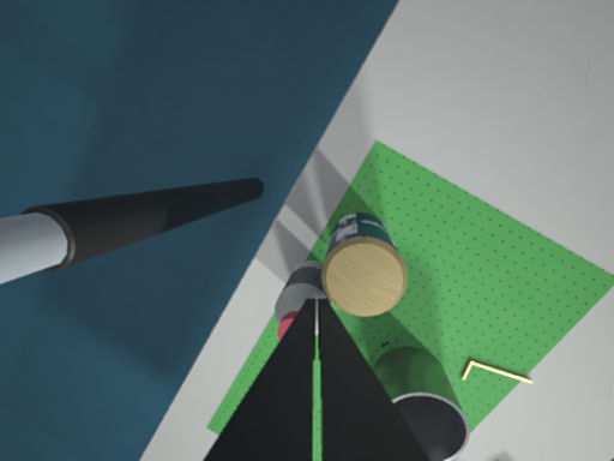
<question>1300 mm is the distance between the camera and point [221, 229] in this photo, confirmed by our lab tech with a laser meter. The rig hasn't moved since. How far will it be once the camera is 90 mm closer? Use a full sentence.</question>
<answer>Going by the figure you gave, it's 1210 mm.</answer>
